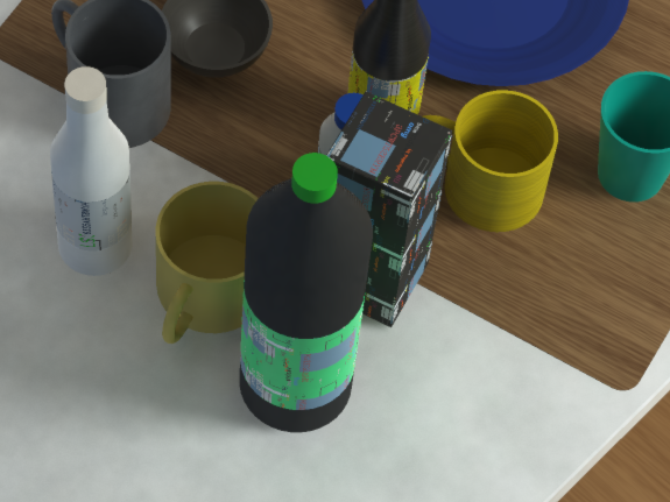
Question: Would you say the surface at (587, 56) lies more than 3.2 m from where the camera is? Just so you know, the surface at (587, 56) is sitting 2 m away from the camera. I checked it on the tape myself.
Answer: No

